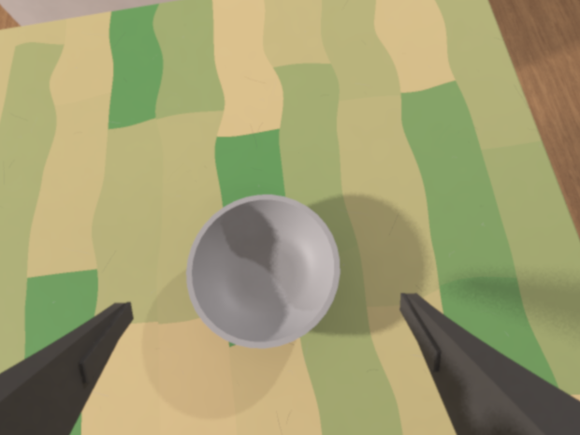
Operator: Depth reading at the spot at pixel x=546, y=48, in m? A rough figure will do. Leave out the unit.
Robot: 1.12
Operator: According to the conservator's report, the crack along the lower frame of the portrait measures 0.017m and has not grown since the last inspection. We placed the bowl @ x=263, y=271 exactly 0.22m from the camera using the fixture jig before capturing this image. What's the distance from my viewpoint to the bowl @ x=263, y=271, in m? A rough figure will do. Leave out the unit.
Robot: 0.22
